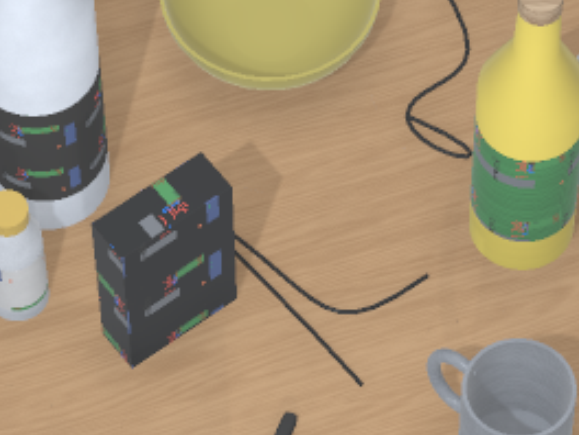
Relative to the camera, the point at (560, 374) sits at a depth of 2.68 m.
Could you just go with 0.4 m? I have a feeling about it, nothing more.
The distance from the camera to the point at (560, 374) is 2.68 m.
